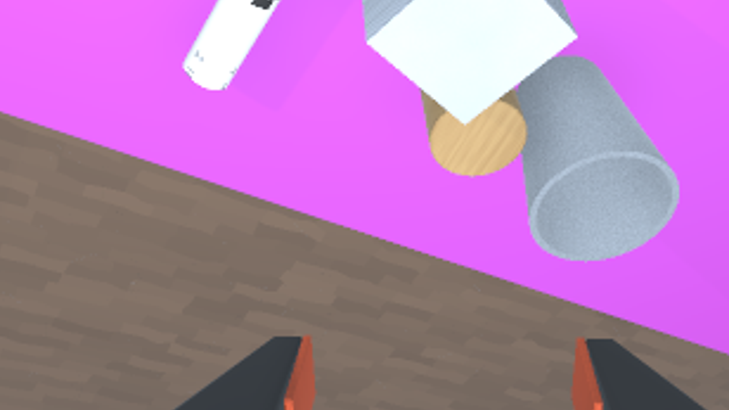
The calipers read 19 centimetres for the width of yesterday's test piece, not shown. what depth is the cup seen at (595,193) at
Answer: 36.6 centimetres
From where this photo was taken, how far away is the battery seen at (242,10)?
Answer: 32.4 centimetres
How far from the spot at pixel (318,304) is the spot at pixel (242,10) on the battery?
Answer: 132.4 centimetres
